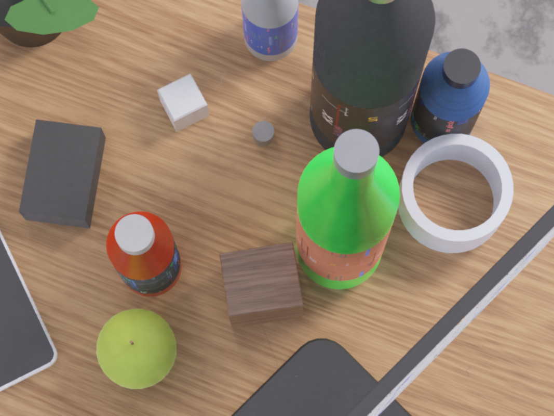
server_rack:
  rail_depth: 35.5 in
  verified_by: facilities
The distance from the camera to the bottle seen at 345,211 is 36.9 in.
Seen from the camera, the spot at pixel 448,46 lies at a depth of 83.8 in.
